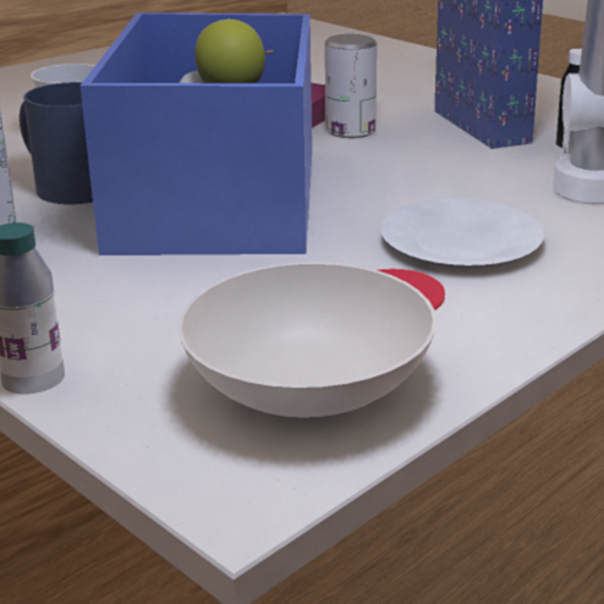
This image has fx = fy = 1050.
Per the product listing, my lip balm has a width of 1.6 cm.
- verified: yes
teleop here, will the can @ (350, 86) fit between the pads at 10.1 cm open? Yes.
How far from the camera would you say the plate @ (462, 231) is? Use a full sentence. The plate @ (462, 231) sits 108.1 cm from the camera.
